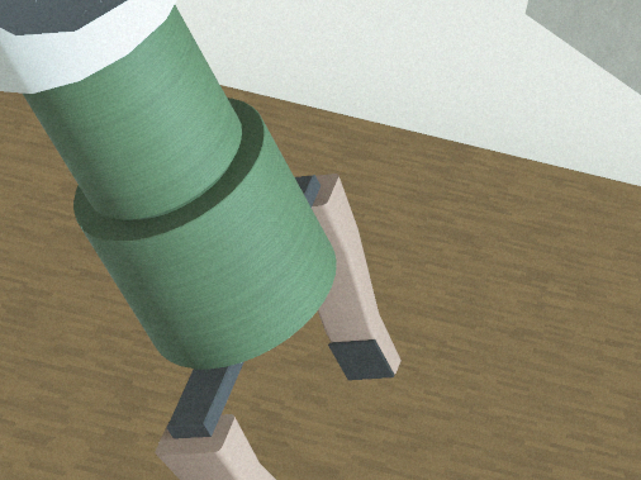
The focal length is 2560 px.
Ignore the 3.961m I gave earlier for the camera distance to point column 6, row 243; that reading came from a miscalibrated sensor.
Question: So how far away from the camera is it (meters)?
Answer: around 4.403m

